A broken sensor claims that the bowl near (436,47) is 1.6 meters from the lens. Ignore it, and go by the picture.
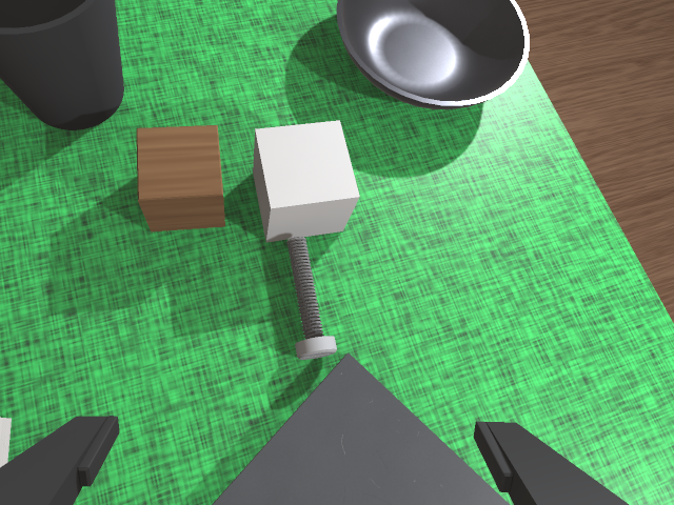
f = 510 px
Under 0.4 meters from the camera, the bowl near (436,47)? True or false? true
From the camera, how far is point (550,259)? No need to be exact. about 0.29 meters
